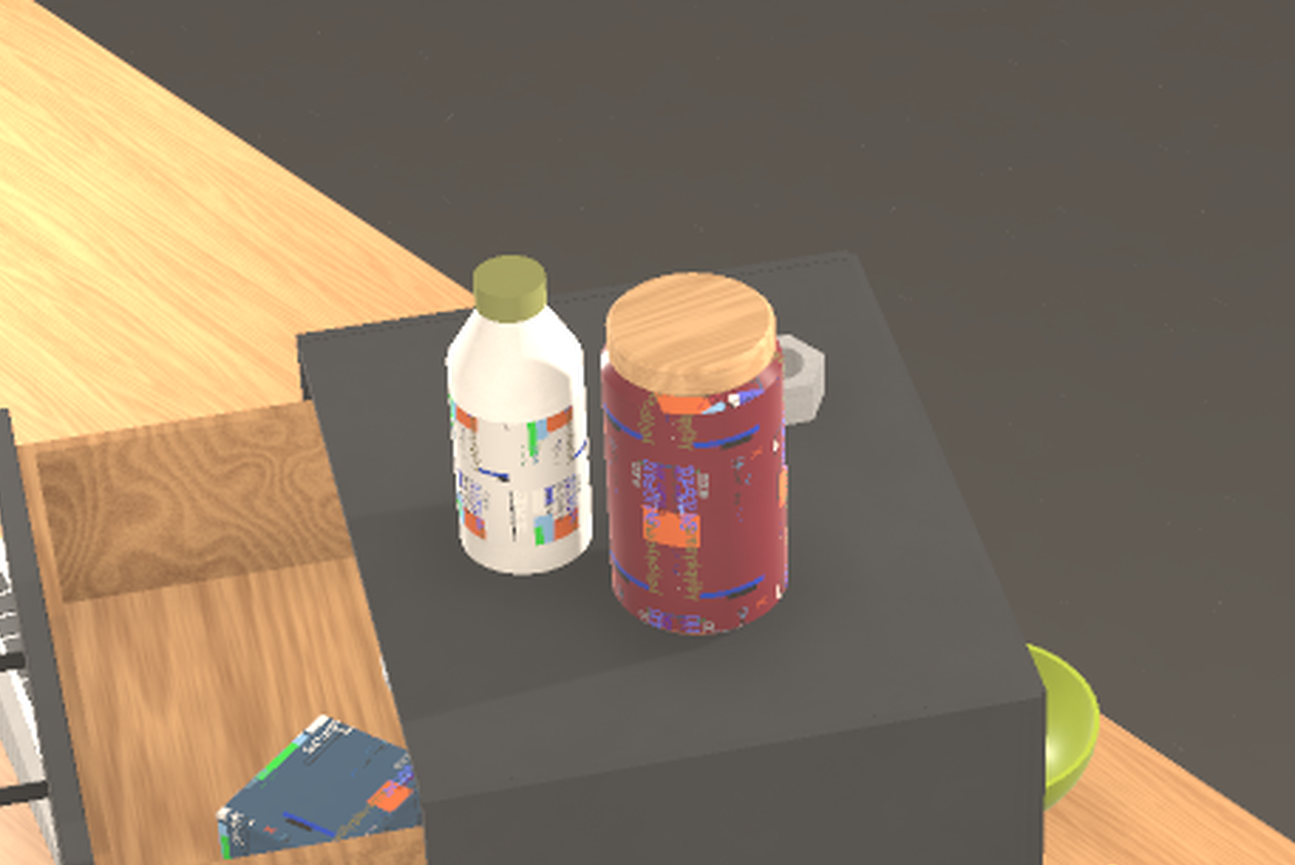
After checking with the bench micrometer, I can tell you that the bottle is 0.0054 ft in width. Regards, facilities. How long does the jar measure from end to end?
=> 0.5 ft
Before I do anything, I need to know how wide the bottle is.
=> 0.0054 ft can't be right. It looks like about 0.2 ft.
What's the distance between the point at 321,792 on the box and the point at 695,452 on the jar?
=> 0.8 ft
